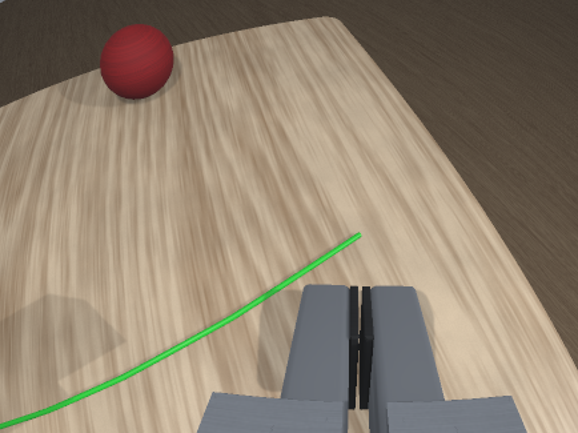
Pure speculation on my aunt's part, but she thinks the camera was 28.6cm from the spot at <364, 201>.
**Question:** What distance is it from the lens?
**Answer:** About 24.6cm

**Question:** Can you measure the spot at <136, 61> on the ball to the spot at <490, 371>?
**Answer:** About 32.4cm

